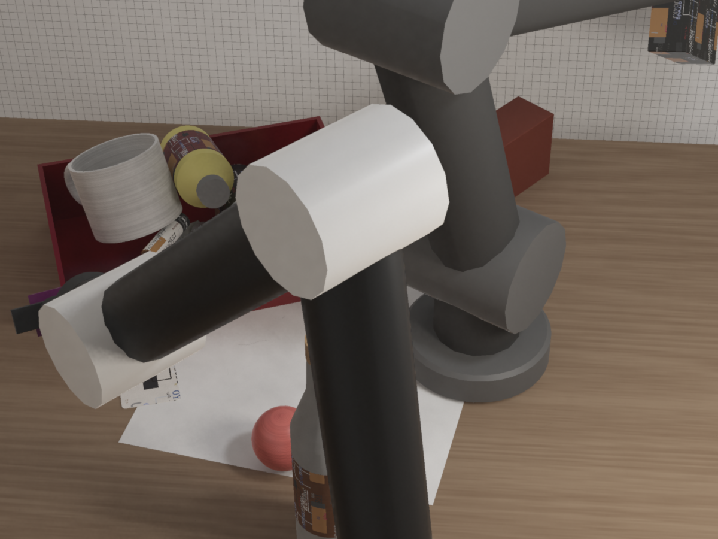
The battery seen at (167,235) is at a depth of 1.4 metres.
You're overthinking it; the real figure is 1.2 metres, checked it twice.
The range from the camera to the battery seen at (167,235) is 1.2 metres.
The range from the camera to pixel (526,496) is 1.1 metres.
